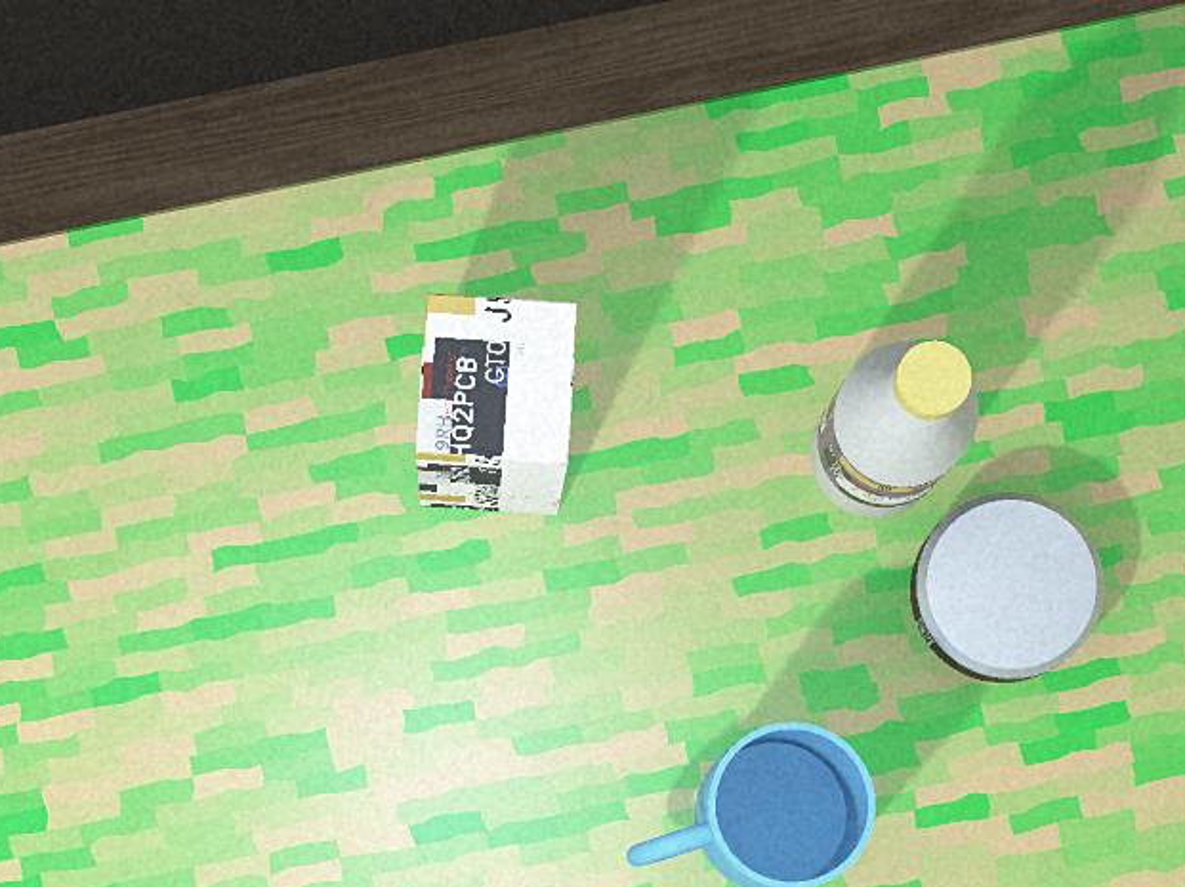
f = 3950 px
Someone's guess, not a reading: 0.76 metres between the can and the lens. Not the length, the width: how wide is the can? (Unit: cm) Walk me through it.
Depth ≈ 178.7 cm
Edges: (939, 656), (1075, 520)
Span in the image = √((1075 - 939)² + (656 - 520)²) = 192 px
Actual span = depth · span in the image / focal length = 178.7 · 192 / 3950 = 8.7 cm
